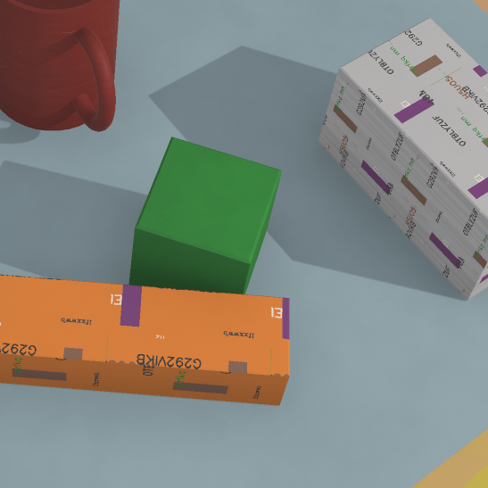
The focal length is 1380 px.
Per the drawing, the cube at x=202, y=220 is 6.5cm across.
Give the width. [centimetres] 6.5cm.
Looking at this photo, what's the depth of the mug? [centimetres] Around 76cm.
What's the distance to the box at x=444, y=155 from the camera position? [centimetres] Around 74.3cm.
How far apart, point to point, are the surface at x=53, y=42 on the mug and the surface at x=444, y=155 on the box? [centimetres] Around 22.2cm.
